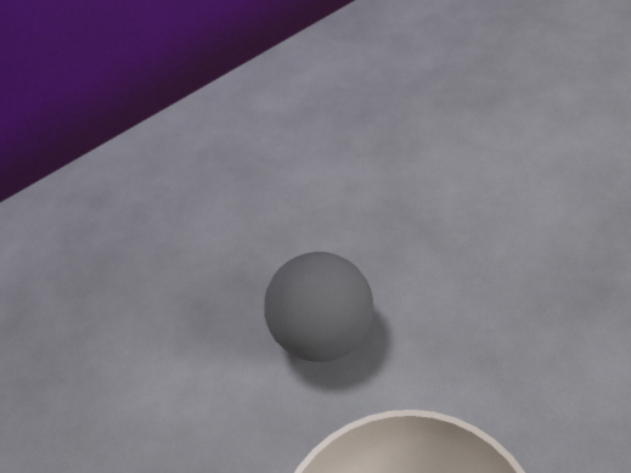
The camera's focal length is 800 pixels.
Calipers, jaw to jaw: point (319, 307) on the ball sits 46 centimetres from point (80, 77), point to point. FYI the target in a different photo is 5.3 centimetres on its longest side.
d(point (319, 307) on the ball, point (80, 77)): 46 centimetres.
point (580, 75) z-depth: 57.6 centimetres.
